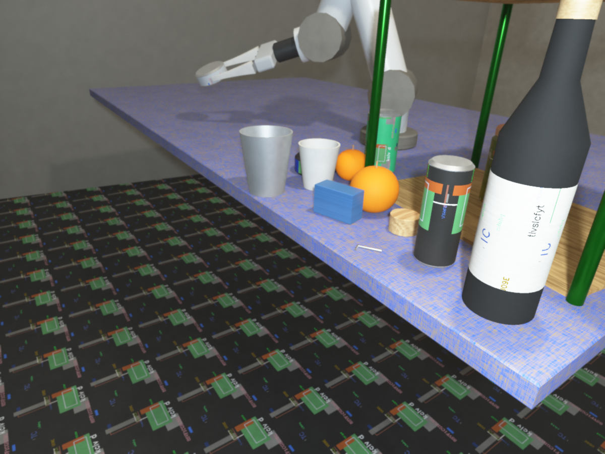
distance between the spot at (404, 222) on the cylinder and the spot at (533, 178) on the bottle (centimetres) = 24.1
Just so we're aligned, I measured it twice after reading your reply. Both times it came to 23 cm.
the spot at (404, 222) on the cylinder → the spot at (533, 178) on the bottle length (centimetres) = 23
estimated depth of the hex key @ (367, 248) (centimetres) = 54.9
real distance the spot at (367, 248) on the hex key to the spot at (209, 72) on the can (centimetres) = 73.5
